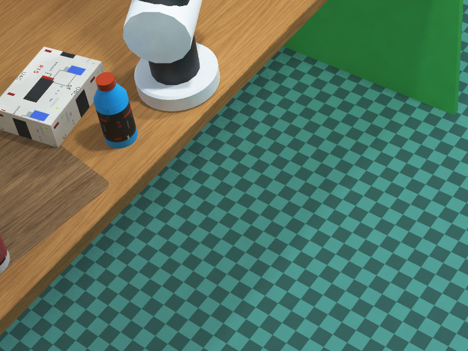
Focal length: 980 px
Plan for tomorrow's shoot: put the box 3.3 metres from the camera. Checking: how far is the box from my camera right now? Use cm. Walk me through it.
Real span ≈ 16.9 cm
Edge pixels: (18, 135), (79, 56)
Span in pixels = √((79 − 18)² + (135 − 56)²) = 100 px
Distance from the camera = focal length × real span ÷ span in pixels = 980 × 16.9 ÷ 100 = 165.6 cm
